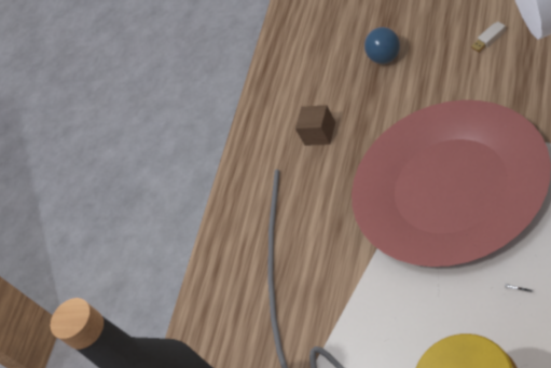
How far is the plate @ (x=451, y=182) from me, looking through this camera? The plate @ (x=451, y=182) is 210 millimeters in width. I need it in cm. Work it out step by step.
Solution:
Actual span: about 21.0 cm (your figure)
Opposite edges: (360, 228), (541, 137)
Span in the image = sqrt((541 - 360)^2 + (228 - 137)^2) = 203 px
Focal length: about 830 px
Distance from the camera = focal length * actual span / span in the image = 830 * 21.0 / 203 = 85.9 cm
